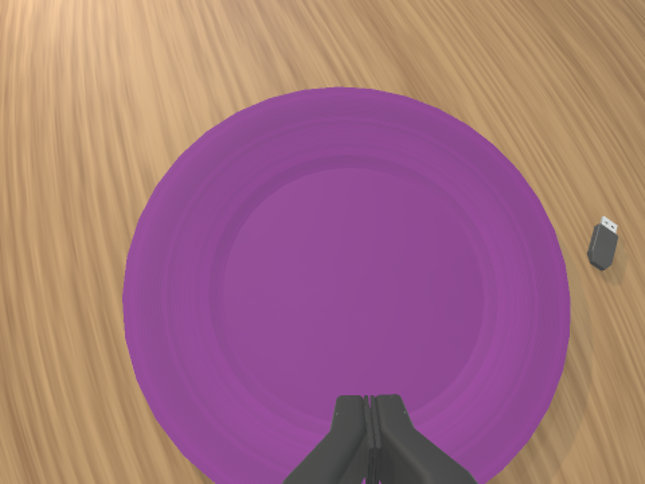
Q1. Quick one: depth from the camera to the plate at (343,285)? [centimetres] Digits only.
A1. 24.7

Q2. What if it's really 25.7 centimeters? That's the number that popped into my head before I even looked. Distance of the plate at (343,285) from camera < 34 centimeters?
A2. Yes.

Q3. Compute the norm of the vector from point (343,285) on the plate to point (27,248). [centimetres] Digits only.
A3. 20.5

